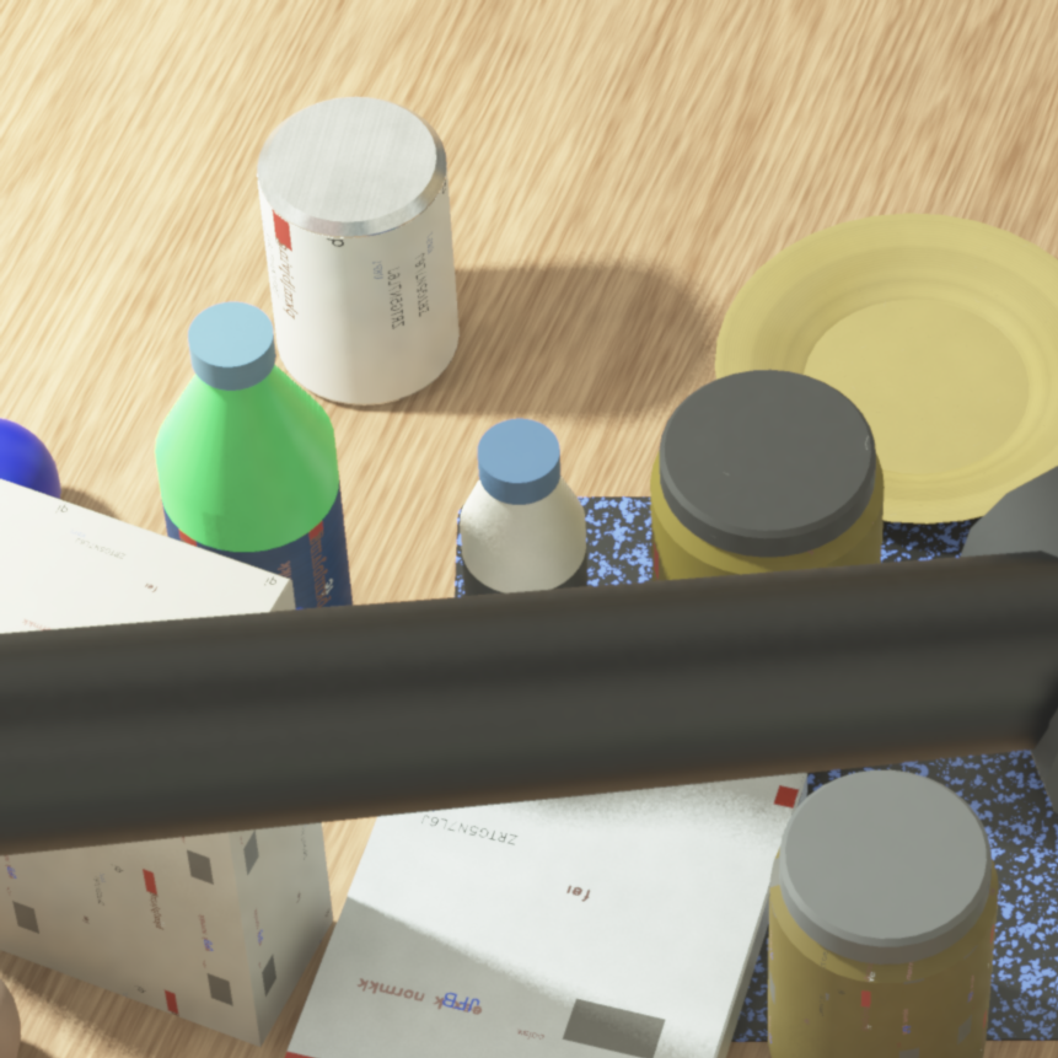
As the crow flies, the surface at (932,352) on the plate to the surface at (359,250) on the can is 25 cm.
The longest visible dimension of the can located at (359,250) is 13 cm.
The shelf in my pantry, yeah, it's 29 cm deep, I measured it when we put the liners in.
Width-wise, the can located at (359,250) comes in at 7 cm.
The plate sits 185 cm from the camera.
